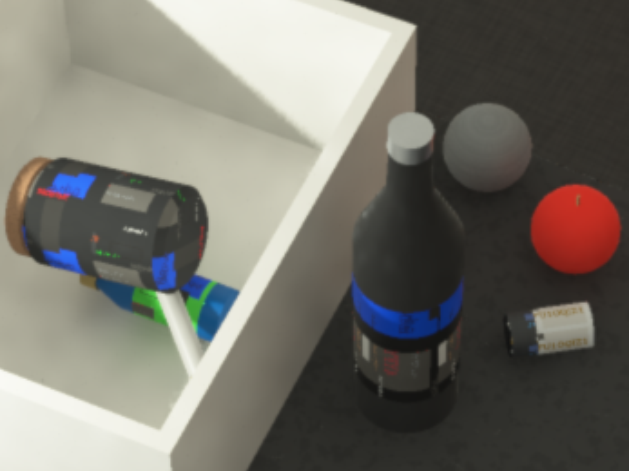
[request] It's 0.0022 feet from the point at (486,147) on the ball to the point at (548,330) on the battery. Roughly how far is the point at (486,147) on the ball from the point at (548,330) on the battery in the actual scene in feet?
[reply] It looks closer to 0.5 feet, so I'd double-check that 0.0022 feet.
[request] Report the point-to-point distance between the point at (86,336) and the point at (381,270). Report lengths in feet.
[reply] Approx. 1 foot.
